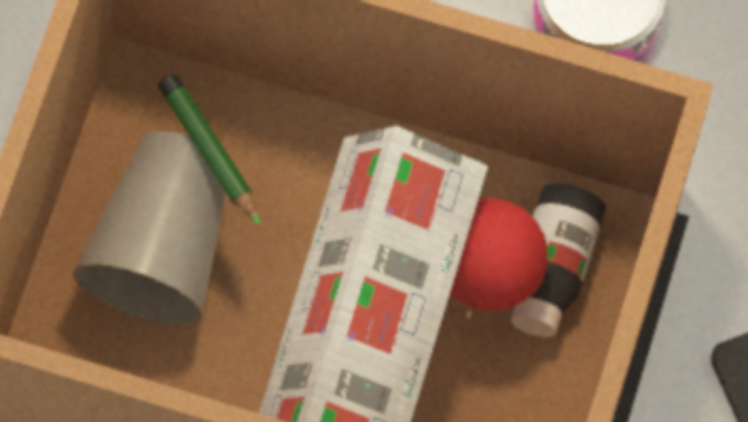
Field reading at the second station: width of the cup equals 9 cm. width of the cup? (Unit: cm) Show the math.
Physical size = 9.0 cm (your figure)
There's nothing to calculate: the width is 9.0 cm.
